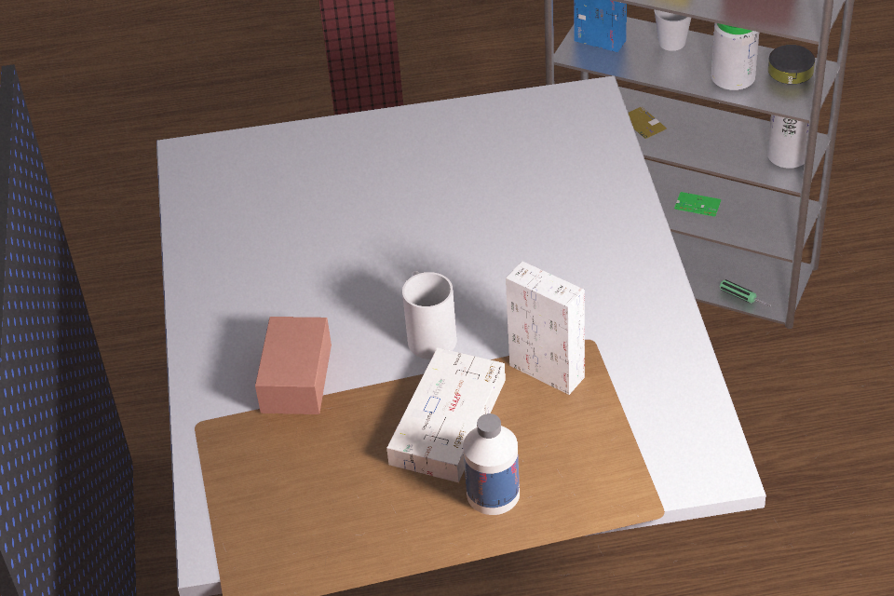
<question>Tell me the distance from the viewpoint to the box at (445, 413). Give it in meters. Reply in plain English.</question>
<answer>Depth: 2.28 m.</answer>
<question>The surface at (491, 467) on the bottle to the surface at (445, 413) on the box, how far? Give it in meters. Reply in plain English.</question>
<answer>Estimated: 0.17 m.</answer>
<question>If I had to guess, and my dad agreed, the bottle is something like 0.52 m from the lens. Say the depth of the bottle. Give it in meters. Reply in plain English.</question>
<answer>About 2.13 m from the camera.</answer>
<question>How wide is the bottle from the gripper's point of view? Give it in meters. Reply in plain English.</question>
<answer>The bottle: about 0.07 m.</answer>
